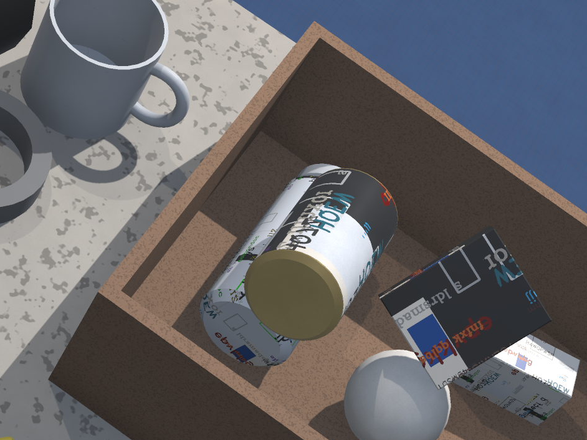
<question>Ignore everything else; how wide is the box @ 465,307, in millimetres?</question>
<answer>87 millimetres.</answer>
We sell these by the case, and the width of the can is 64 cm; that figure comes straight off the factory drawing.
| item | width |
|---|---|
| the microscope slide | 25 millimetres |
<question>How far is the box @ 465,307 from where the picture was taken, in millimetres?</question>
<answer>1041 millimetres.</answer>
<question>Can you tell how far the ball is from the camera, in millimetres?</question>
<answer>1062 millimetres.</answer>
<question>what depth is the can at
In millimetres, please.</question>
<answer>982 millimetres.</answer>
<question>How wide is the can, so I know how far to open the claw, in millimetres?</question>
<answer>It looks closer to 64 millimetres, so I'd double-check that 64 cm.</answer>
